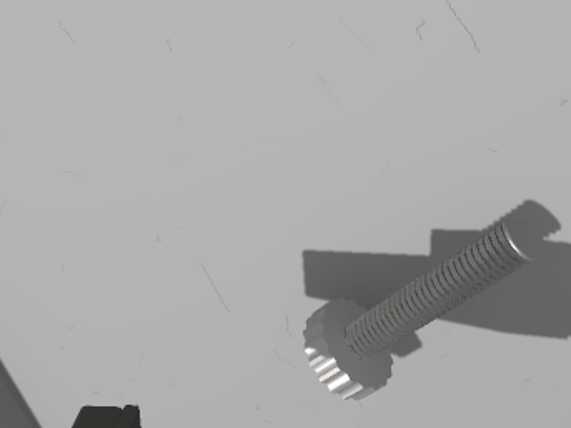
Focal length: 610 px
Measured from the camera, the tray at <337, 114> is 108 mm away.
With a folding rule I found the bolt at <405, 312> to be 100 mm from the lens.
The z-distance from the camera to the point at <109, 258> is 134 mm.
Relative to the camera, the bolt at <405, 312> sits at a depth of 100 mm.
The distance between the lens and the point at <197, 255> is 125 mm.
